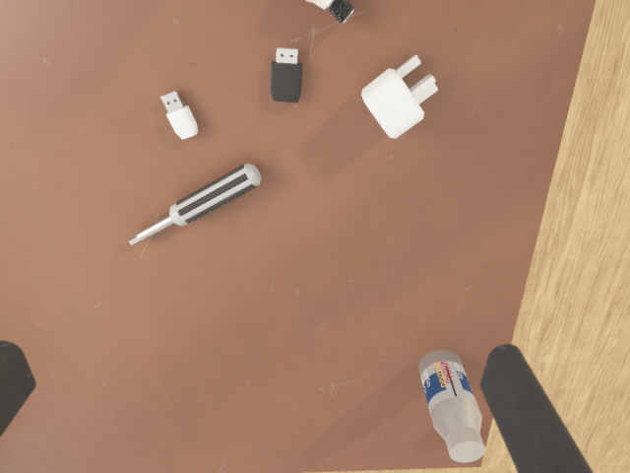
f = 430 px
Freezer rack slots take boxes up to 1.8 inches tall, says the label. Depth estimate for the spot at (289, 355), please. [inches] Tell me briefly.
17.2 inches.
